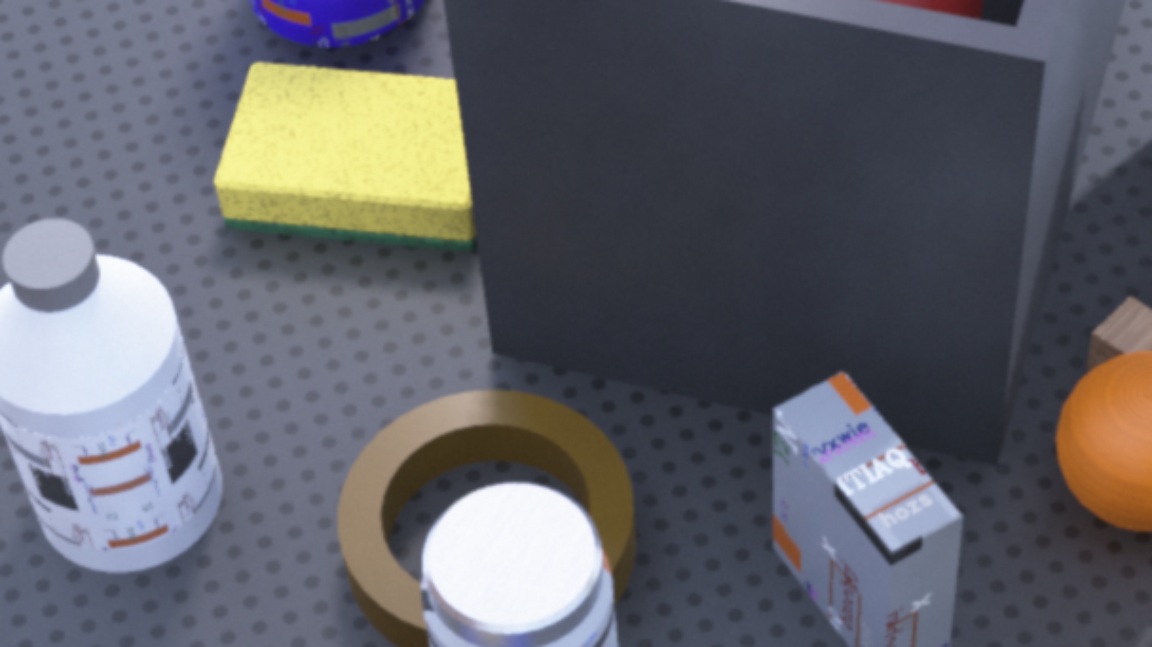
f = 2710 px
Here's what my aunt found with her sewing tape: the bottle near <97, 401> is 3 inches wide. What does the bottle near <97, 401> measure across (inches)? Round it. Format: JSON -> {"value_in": 3}
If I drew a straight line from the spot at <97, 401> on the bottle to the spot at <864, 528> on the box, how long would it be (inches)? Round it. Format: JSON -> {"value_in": 12}
